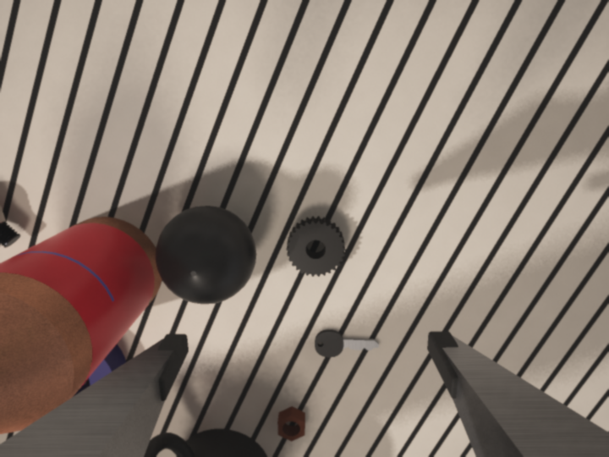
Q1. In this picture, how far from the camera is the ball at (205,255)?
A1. 22.1 cm, roughly.

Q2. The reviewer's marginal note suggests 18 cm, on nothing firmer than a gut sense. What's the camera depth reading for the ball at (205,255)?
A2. Its depth is about 22.1 cm.

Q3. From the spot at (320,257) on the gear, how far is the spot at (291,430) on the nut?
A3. Roughly 13.8 cm in a straight line.

